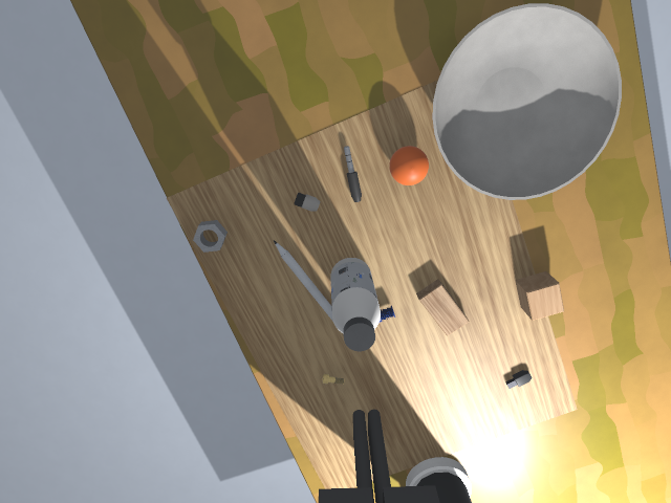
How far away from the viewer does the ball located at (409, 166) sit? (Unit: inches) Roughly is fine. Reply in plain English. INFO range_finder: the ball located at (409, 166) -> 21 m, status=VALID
That 21 m doesn't fit this picture. I'd estimate 21in.
